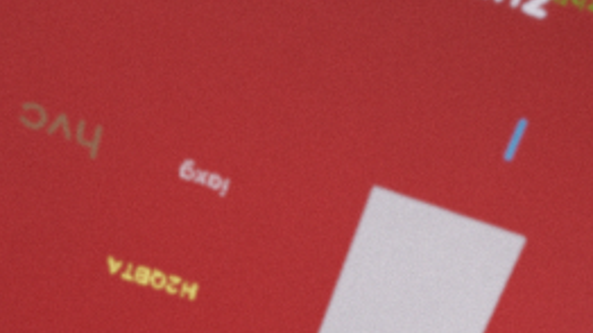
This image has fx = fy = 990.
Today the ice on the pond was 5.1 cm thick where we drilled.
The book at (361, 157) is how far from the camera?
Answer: 8.8 cm.
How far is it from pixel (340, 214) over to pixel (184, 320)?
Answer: 2 cm.
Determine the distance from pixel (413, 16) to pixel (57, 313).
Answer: 4.6 cm.
